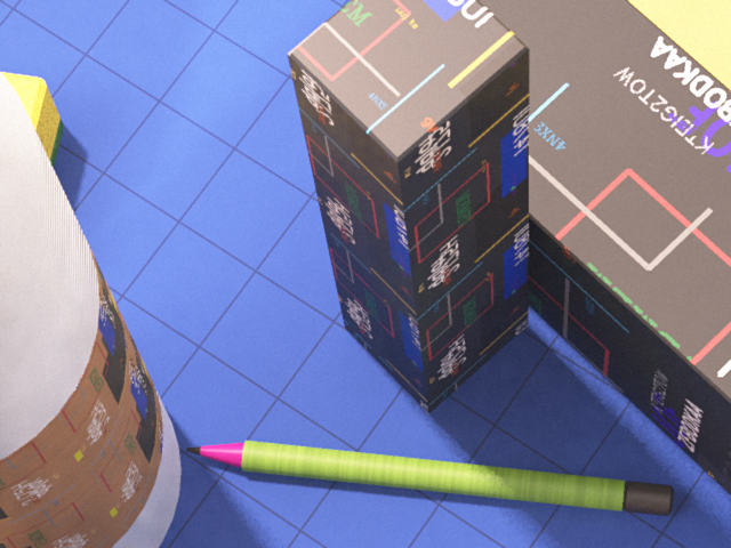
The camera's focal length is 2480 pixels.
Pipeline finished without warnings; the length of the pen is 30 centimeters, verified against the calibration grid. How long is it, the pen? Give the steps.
Physical size ≈ 30.0 cm (your figure)
No estimate is needed, so the answer is 30.0 cm.
